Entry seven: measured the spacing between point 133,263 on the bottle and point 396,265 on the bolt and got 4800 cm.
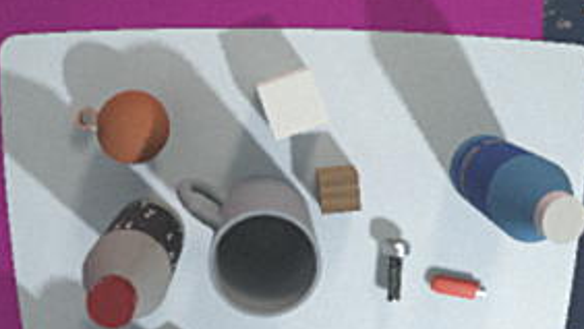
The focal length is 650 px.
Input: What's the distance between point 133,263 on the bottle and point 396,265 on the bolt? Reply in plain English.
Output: Roughly 21.6 cm. The 4800 cm figure must have the wrong number or unit.
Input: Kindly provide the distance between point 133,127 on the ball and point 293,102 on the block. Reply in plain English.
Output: Approximately 11.2 cm.
